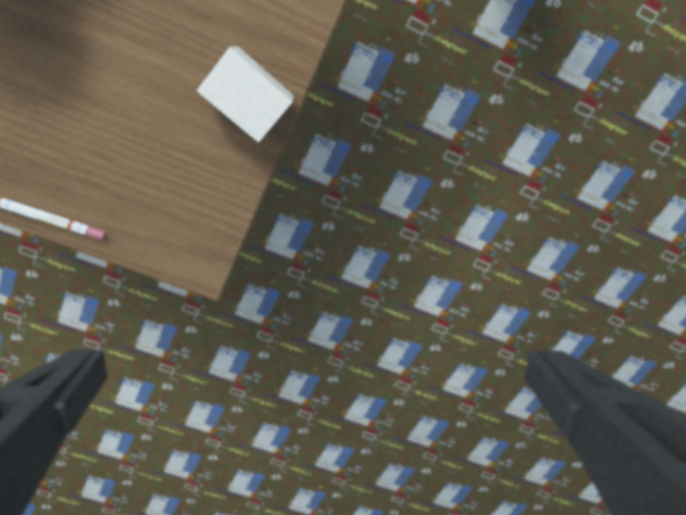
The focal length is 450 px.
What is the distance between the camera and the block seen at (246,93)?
~273 mm
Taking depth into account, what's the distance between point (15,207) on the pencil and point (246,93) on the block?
~205 mm
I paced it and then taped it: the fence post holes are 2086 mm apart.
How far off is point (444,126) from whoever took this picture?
~935 mm
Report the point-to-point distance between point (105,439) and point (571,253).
~1315 mm
